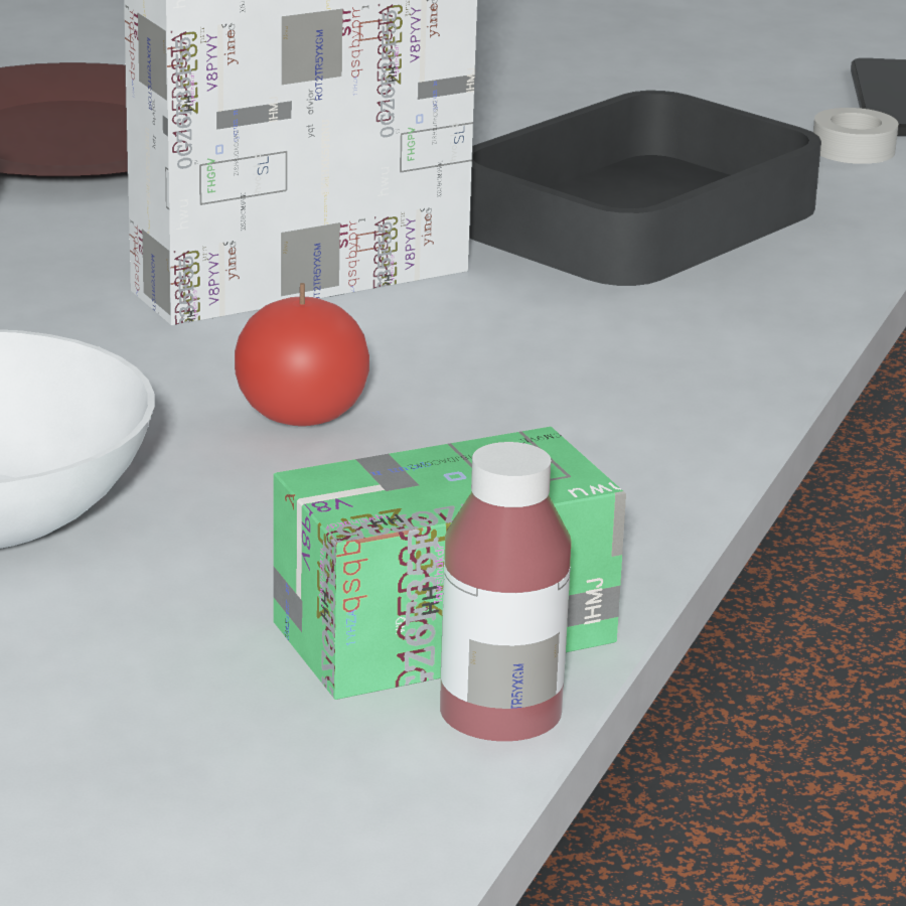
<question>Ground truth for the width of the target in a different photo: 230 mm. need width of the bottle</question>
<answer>48 mm</answer>
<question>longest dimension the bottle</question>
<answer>117 mm</answer>
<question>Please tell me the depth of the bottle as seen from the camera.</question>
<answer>1037 mm</answer>
